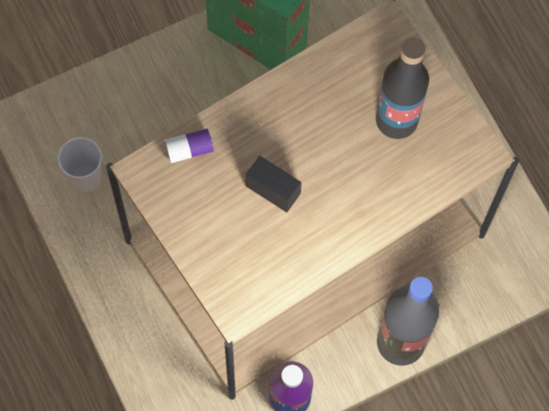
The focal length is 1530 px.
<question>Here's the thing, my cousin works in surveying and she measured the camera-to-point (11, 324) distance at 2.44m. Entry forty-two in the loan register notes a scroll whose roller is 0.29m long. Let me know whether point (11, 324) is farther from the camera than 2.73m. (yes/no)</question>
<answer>no</answer>
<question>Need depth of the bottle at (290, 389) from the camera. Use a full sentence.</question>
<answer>In camera coordinates, the bottle at (290, 389) has a depth of 1.78m.</answer>
